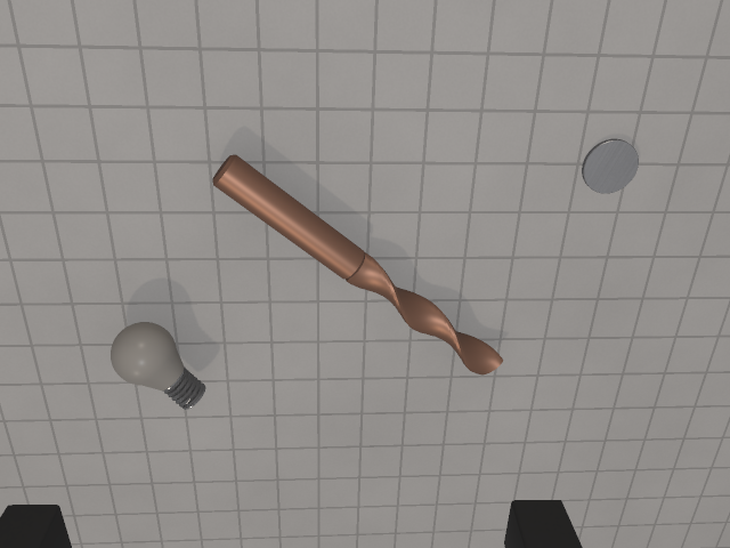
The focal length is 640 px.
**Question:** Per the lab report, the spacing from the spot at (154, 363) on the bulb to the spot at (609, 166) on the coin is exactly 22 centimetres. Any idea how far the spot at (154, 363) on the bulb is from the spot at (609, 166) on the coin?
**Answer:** 22 centimetres

